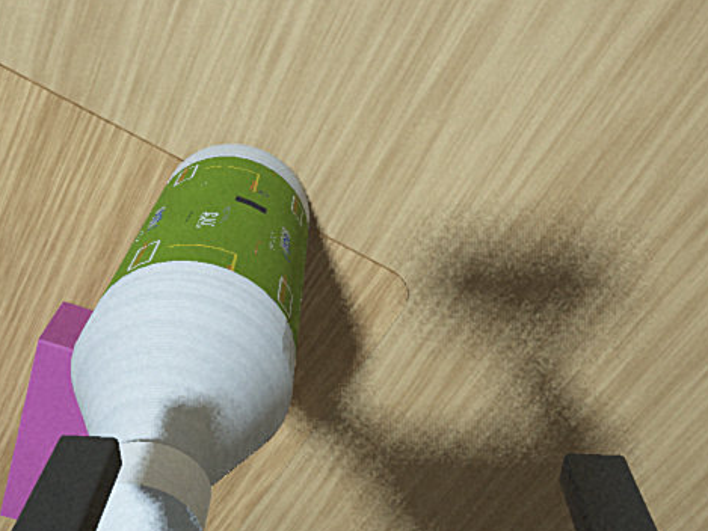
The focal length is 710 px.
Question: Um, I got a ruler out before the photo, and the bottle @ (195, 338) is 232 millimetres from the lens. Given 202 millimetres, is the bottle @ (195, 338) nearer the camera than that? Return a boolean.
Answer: false

